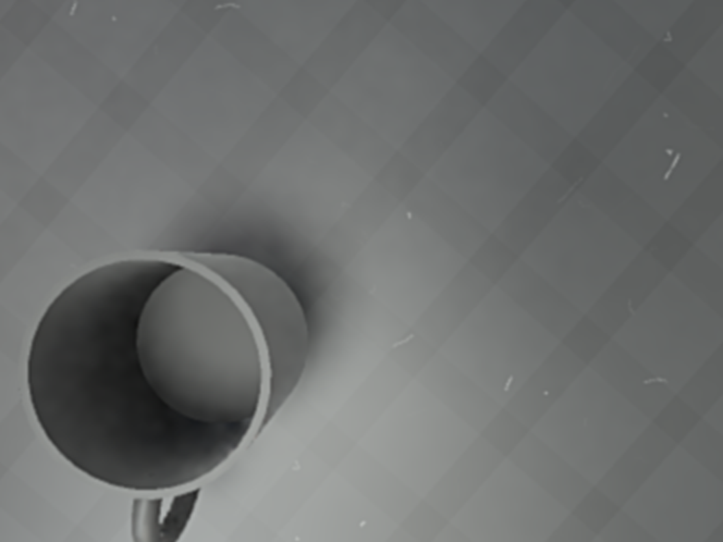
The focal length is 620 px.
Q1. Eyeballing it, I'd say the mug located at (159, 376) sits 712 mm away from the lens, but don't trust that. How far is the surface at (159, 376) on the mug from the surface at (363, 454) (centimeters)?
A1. ~10.4 cm

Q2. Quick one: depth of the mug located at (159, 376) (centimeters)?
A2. 30 cm from the camera.

